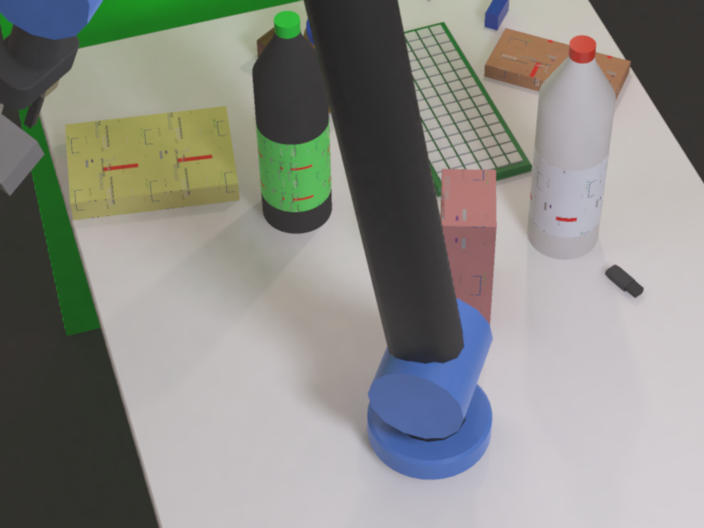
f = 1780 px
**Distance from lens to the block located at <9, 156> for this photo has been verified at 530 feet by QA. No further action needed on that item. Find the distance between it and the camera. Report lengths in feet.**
About 6.1 feet, going by the photo. Is 530 feet a typo?

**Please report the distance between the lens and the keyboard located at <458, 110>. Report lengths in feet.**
7.7 feet

